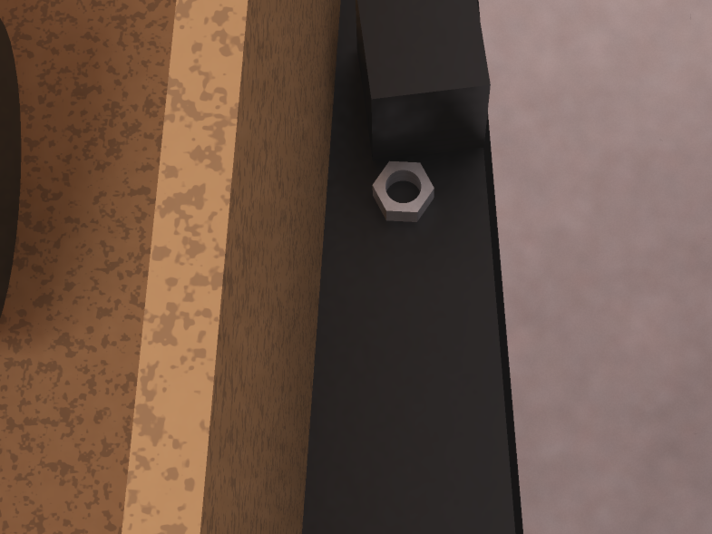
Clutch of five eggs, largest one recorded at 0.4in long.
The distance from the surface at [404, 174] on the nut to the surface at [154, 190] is 2.4in.
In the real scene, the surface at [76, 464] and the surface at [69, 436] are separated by 0.3in, point to point.
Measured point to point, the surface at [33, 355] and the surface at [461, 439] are 4in apart.
